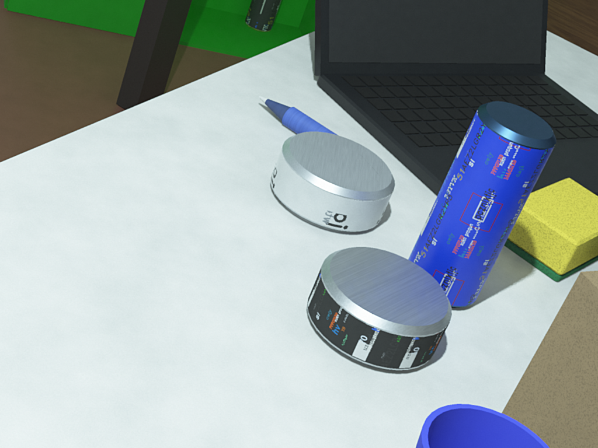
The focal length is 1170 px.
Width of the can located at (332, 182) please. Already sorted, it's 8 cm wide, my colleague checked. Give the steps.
Real size = 8.0 cm (your figure)
Answer: 8.0 cm
